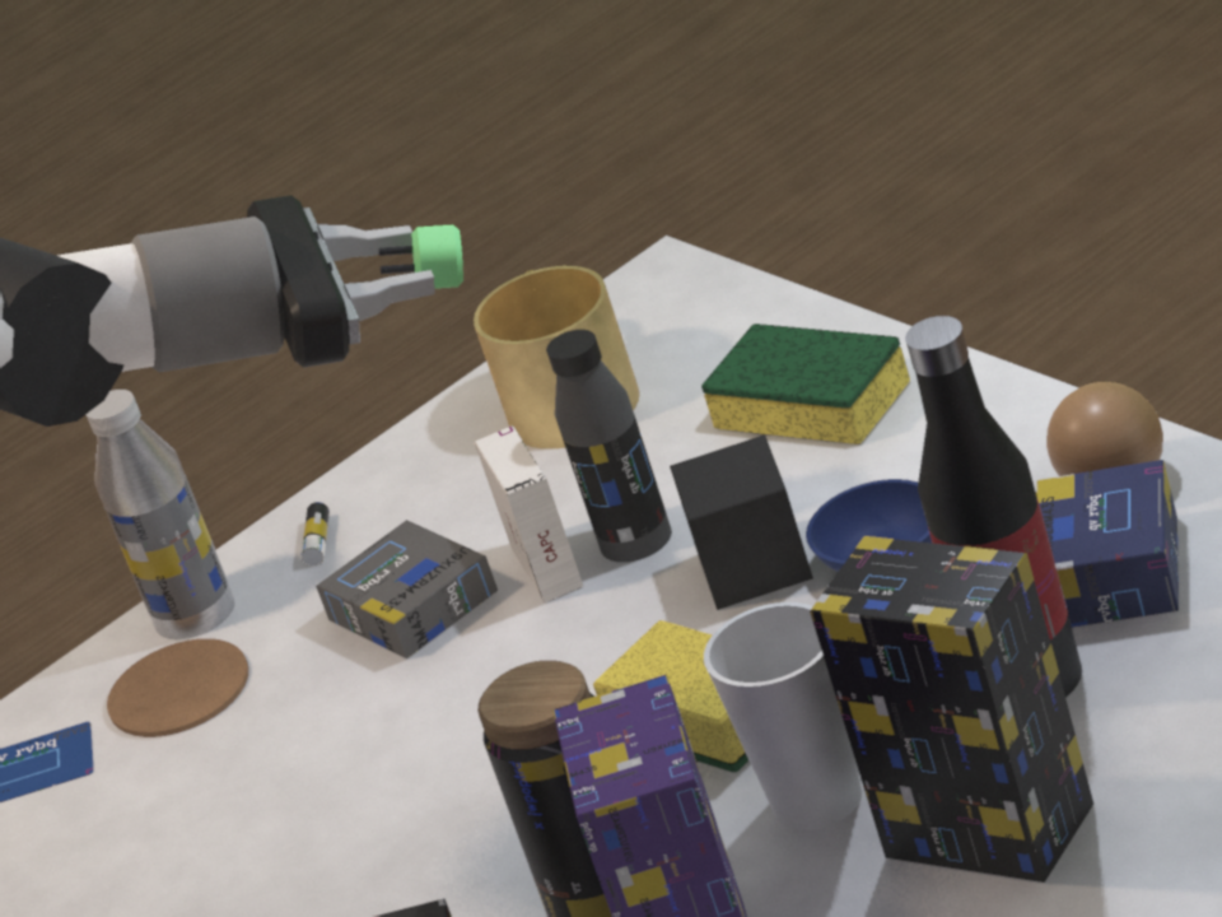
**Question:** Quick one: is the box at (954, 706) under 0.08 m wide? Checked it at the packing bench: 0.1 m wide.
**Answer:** no

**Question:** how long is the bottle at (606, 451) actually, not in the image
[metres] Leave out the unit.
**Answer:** 0.13

